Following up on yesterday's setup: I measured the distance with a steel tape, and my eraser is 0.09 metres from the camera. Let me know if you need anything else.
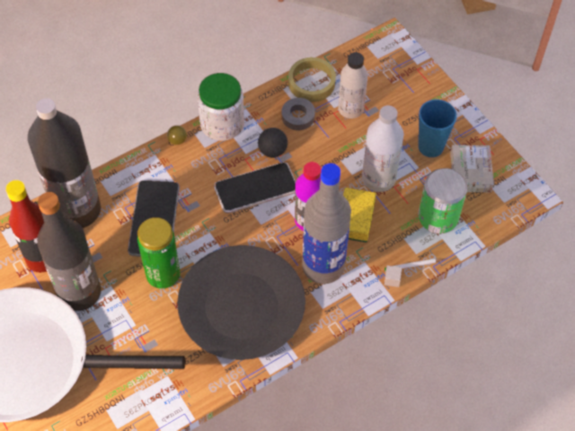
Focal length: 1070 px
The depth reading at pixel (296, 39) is 3.14 metres.
